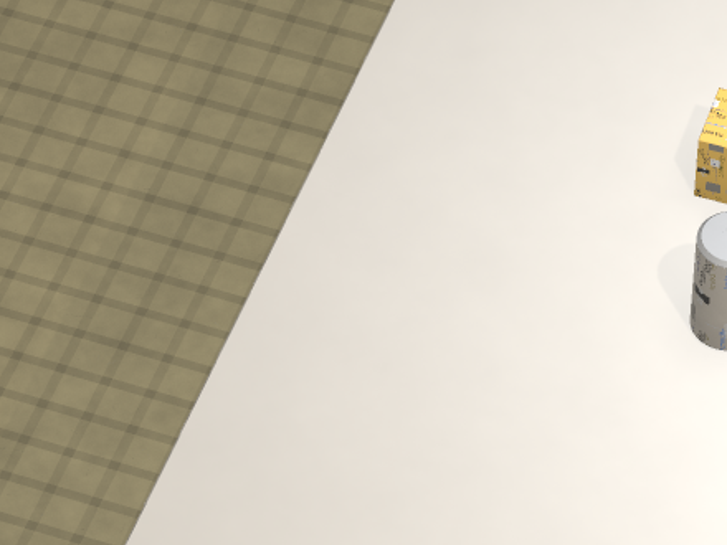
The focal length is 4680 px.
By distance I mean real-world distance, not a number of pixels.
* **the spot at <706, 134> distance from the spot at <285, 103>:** 1.08 meters.
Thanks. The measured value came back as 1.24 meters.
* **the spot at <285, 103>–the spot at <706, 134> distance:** 1.24 meters.
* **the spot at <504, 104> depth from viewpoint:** 4.96 meters.
